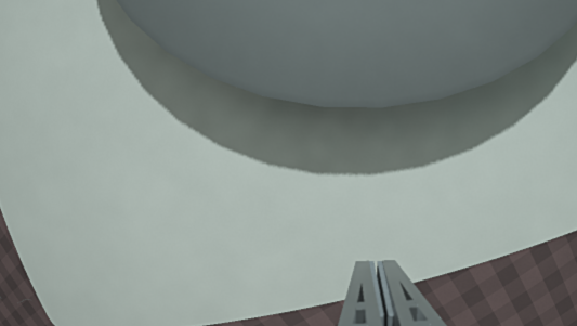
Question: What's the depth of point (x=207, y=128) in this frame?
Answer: 16.7 cm from the camera.

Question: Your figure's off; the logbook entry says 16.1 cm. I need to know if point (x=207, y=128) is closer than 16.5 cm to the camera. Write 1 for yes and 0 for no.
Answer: 1

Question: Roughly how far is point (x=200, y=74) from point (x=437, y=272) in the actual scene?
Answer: 13 cm

